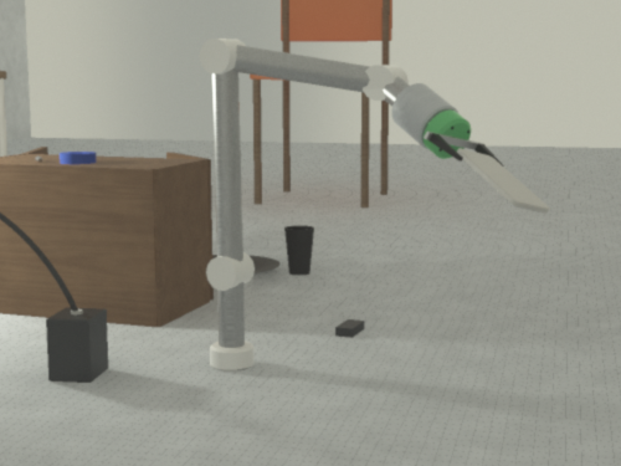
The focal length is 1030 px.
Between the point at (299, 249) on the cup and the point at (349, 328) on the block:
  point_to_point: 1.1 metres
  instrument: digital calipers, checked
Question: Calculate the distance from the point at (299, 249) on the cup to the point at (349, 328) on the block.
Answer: 1.1 metres.

